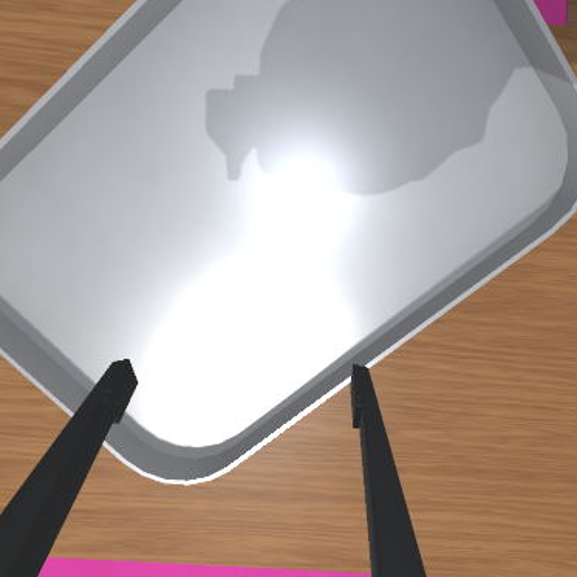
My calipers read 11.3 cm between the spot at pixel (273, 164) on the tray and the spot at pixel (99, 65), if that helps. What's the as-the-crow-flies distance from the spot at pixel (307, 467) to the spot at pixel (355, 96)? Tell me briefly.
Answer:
28.2 cm
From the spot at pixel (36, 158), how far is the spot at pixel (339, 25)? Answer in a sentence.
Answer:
It comes to 21.1 cm.
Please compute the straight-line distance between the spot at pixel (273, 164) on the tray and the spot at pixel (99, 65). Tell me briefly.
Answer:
Using the given value, 11.3 cm.
